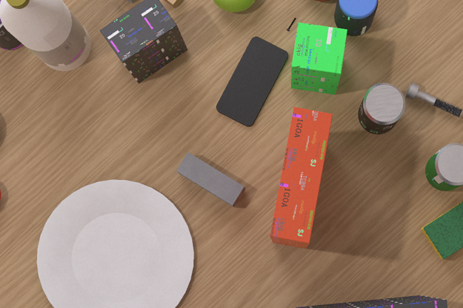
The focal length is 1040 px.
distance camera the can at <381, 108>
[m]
1.6 m

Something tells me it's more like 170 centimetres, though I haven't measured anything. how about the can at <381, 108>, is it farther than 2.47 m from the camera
No

